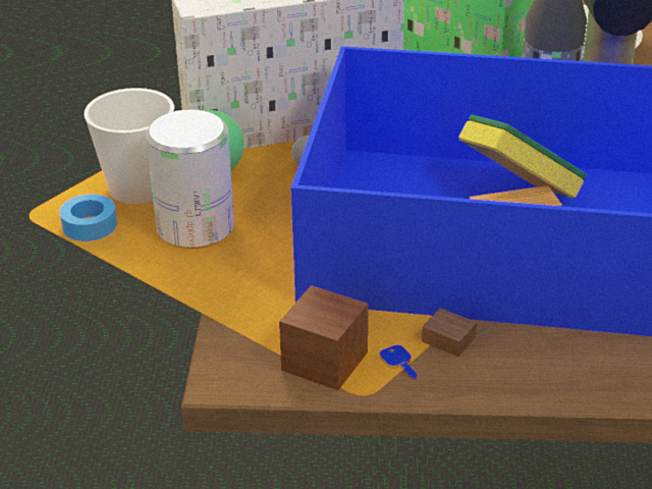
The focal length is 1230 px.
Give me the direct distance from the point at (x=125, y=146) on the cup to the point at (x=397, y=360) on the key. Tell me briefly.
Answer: Roughly 344mm in a straight line.
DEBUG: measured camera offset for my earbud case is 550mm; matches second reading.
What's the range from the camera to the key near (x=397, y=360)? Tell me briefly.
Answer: 1009mm or so.
